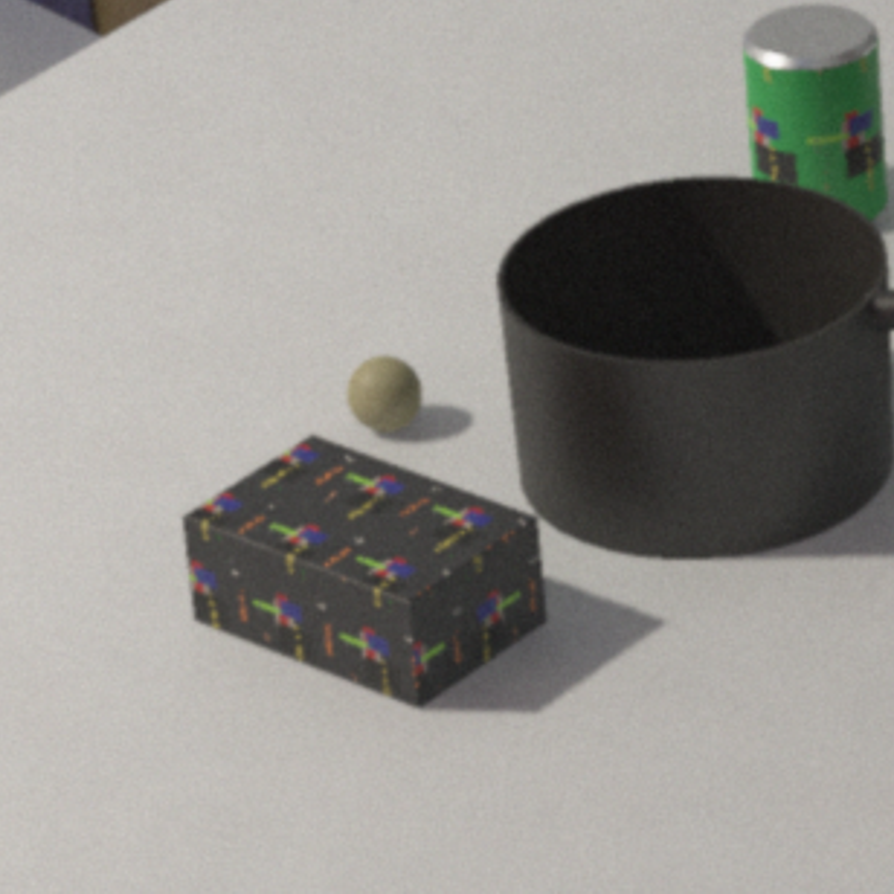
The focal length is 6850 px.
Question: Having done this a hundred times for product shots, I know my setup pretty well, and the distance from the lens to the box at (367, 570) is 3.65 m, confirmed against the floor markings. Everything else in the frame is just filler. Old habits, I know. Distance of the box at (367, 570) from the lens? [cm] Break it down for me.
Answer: Depth ≈ 365.0 cm (from the question)
There's nothing to calculate: the depth is 365.0 cm.
